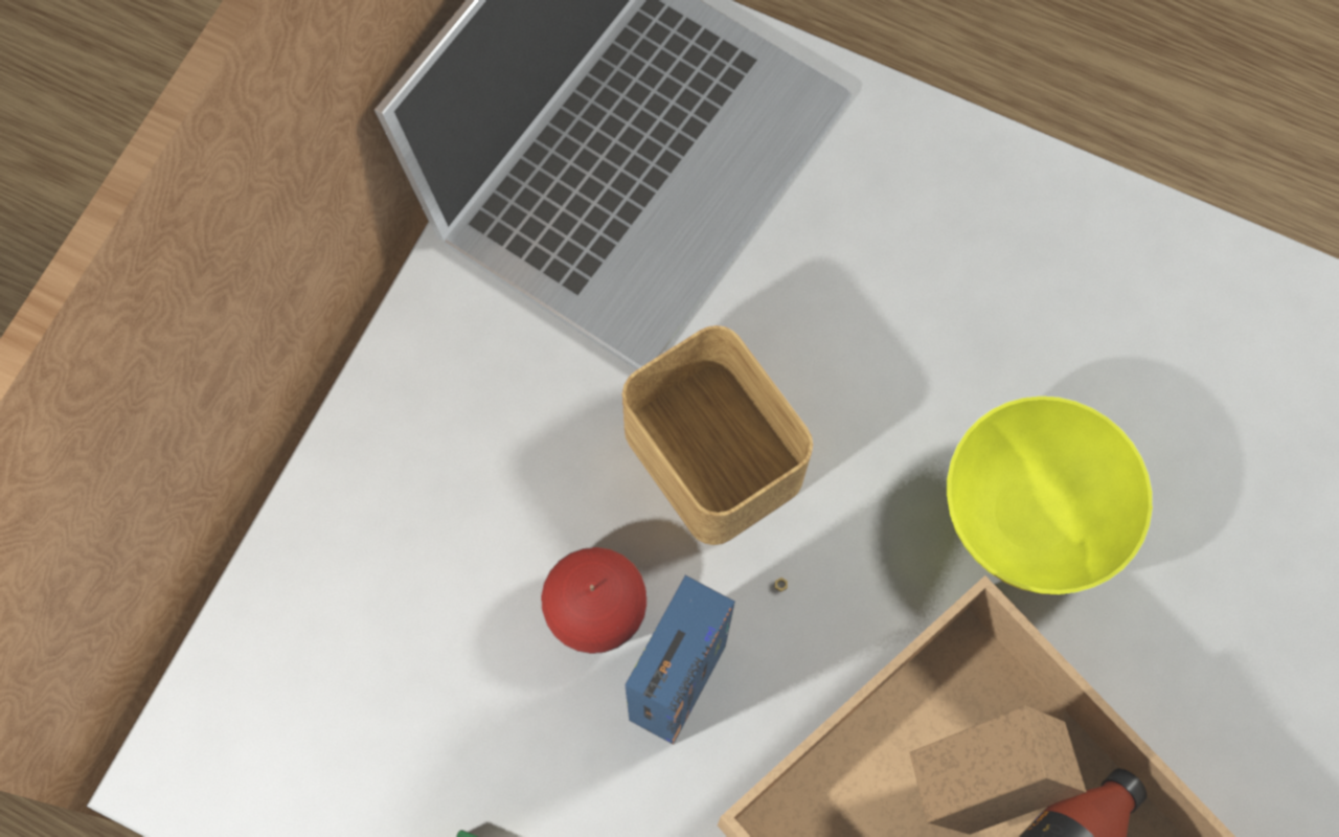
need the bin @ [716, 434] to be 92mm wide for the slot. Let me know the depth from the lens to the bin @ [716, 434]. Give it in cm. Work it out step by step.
True size ≈ 11.6 cm
Opposite edges: (653, 477), (777, 389)
Size in the image = sqrt((777 - 653)^2 + (477 - 389)^2) = 152 px
Focal length ≈ 1680 px
Distance = focal length * true size / size in the image = 1680 * 11.6 / 152 = 128.2 cm
